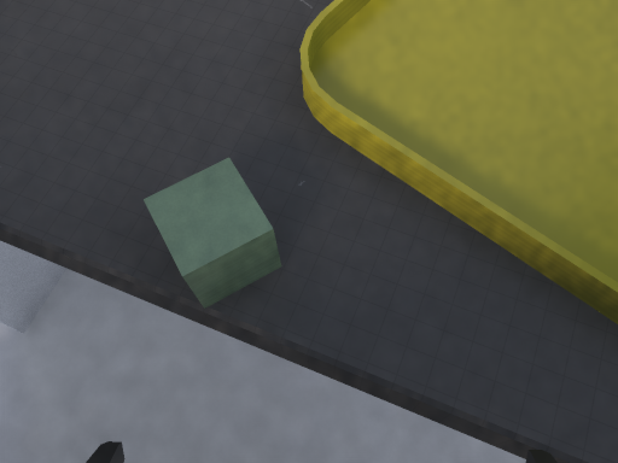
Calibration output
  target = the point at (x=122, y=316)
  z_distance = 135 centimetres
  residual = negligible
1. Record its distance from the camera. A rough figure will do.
135 centimetres
